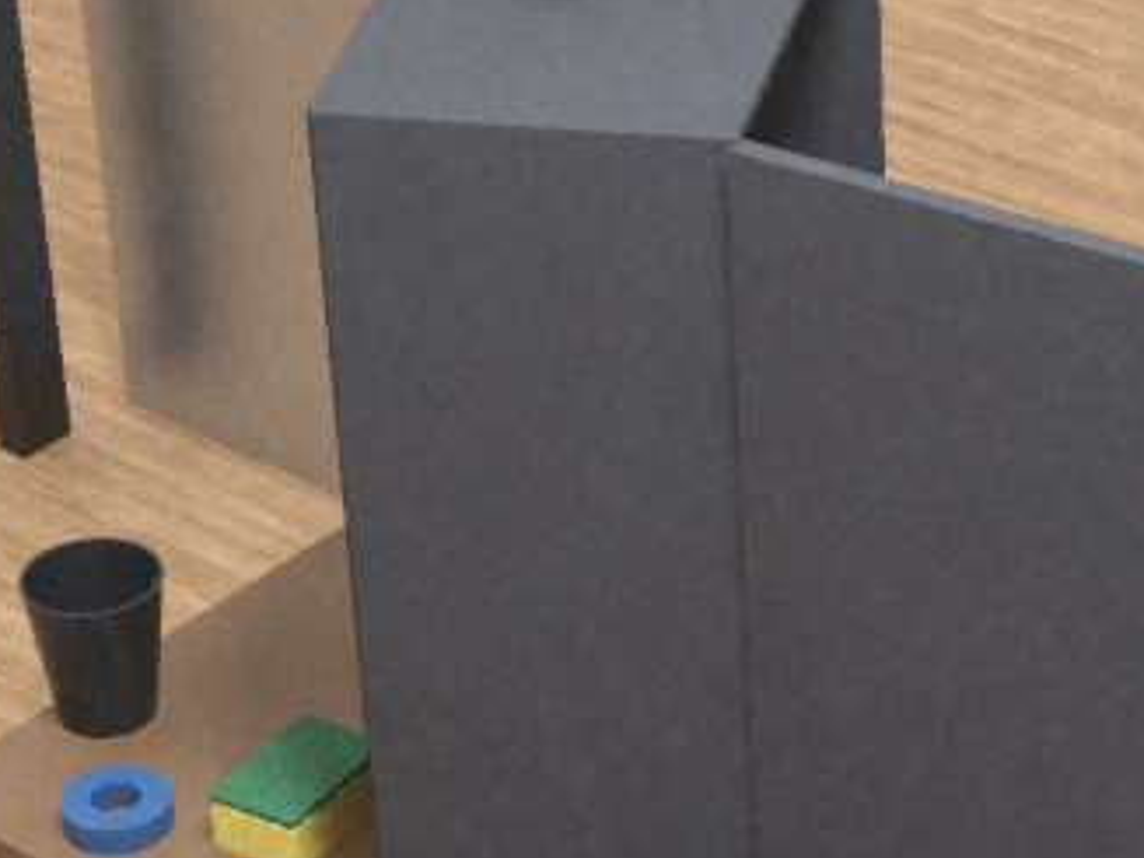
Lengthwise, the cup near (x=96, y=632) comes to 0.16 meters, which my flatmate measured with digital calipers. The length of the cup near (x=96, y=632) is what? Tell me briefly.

It's 0.16 meters long.

